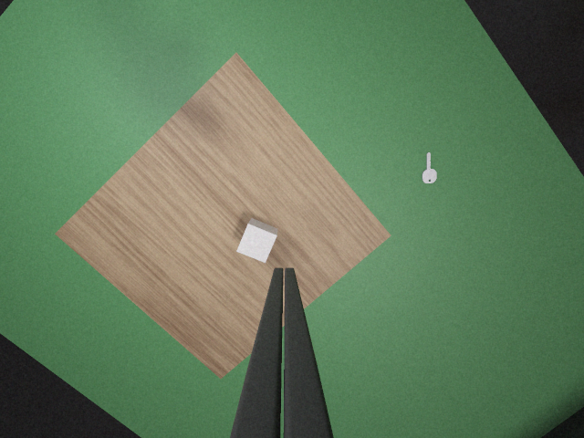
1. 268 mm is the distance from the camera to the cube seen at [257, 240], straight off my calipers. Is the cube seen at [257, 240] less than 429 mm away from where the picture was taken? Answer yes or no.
yes
